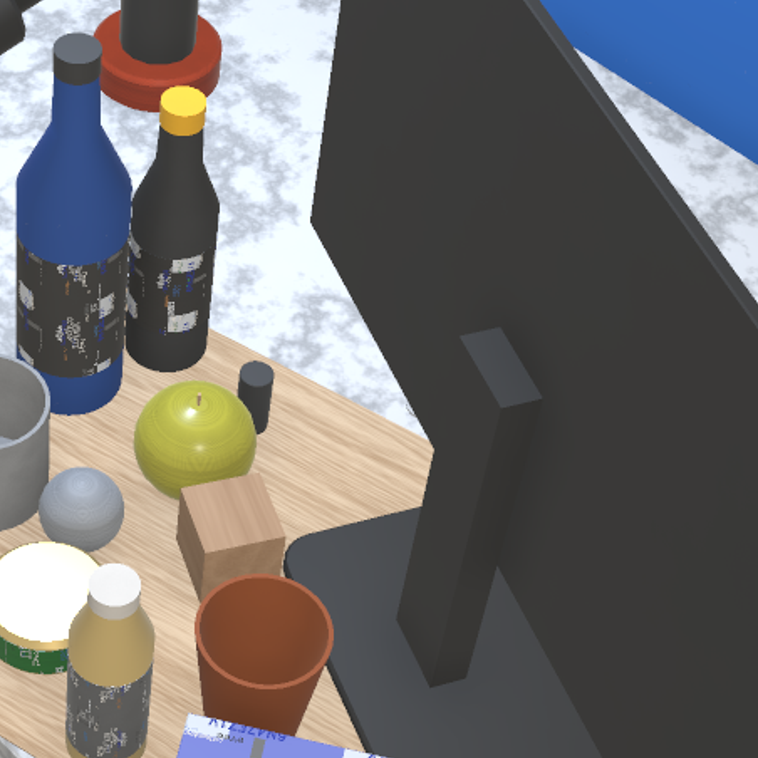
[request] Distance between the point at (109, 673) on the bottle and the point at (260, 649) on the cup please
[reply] 13.9 cm
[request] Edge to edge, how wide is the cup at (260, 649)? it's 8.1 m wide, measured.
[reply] It looks closer to 8.1 cm, so I'd double-check that 8.1 m.
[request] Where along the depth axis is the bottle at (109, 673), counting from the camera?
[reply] 120.7 cm
